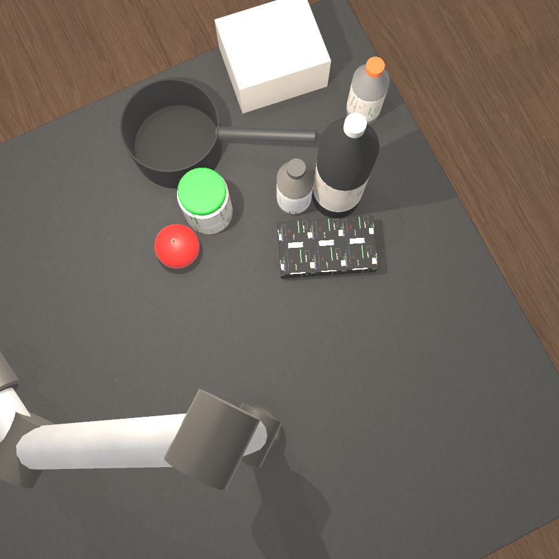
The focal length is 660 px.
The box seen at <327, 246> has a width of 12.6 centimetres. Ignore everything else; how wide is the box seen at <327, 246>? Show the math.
True span ≈ 12.6 cm, as given
So the width is 12.6 cm.
